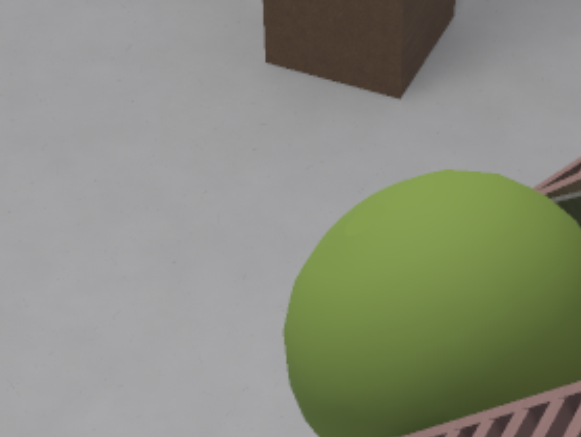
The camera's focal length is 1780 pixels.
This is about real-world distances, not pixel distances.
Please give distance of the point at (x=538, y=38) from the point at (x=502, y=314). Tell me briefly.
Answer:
Looks like 184.2 cm.
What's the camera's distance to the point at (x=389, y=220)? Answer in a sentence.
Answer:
It's about 31.6 cm away.
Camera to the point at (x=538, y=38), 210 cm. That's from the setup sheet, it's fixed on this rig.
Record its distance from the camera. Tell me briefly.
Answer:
From what you told me, 210 cm.
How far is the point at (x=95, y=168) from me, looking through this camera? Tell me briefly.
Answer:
194.6 cm from the camera.
